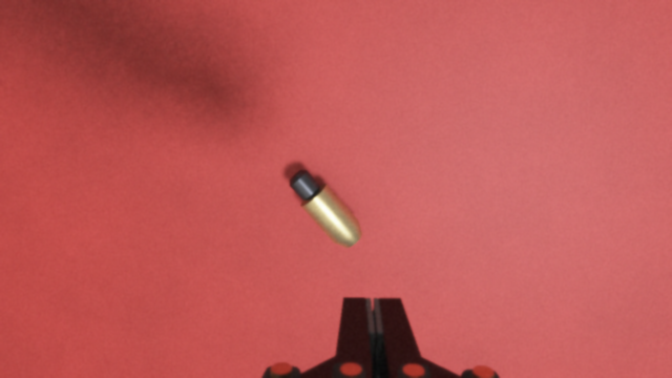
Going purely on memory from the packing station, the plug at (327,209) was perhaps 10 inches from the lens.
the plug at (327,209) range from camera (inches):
12
